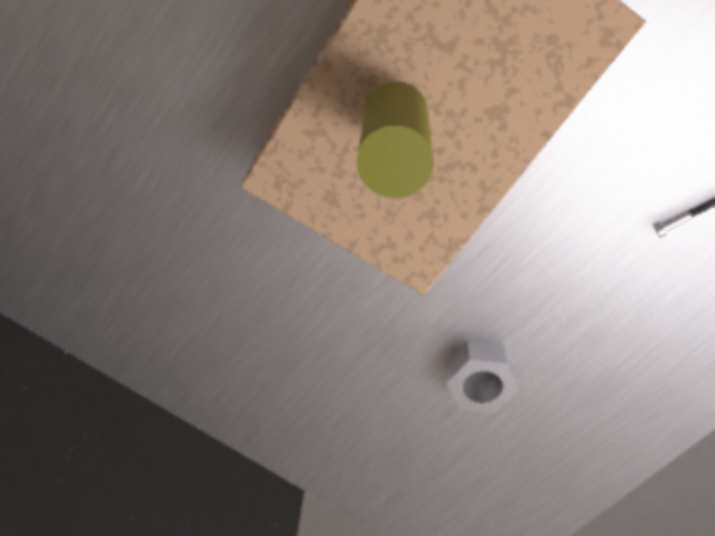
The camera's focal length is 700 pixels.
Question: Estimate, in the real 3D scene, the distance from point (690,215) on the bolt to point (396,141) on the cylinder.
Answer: 6.9 inches

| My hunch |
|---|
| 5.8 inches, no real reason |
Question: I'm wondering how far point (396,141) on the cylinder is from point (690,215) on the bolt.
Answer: 6.9 inches

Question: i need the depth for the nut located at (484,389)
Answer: 14.4 inches

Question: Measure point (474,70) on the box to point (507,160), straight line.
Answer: 1.5 inches

